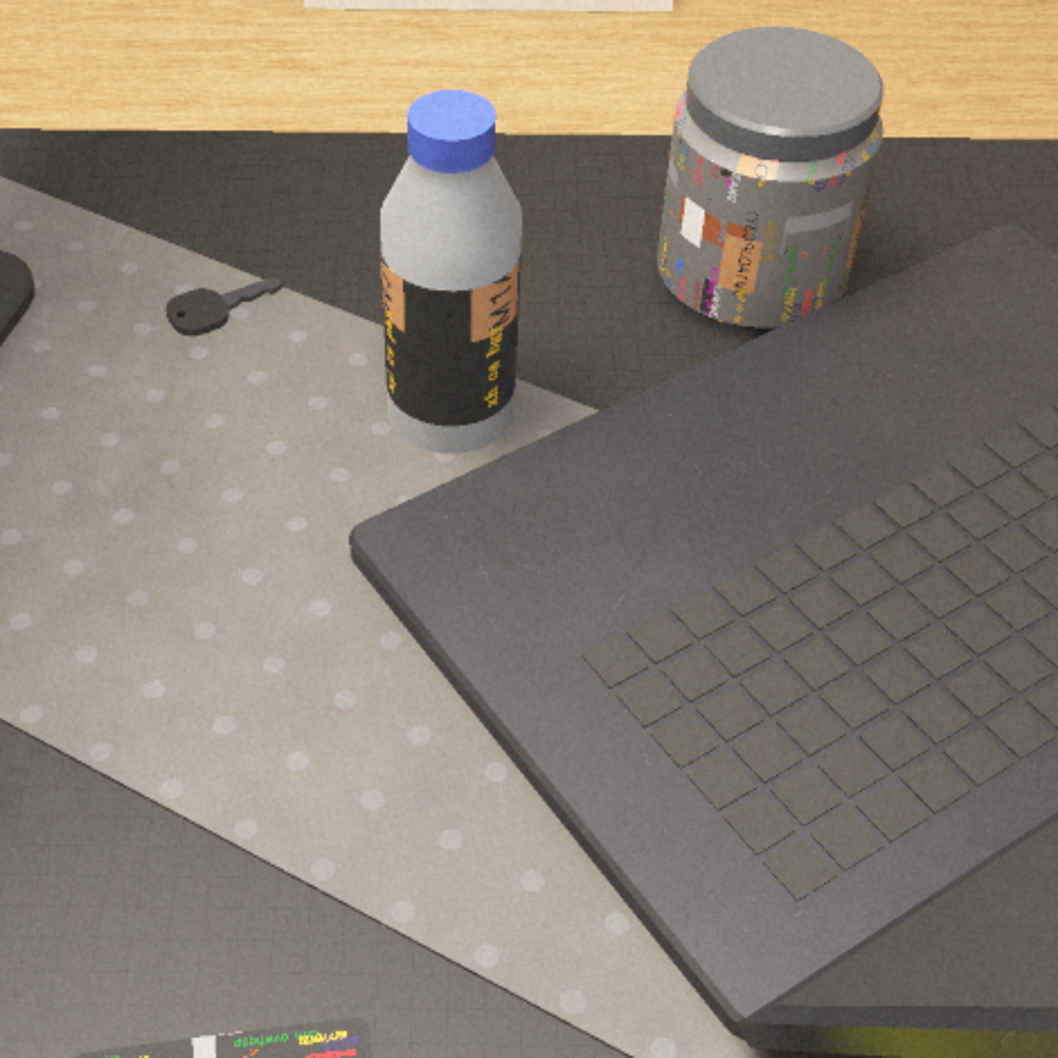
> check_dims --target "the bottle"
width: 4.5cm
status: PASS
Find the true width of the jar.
7.3cm
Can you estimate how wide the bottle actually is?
4.5cm
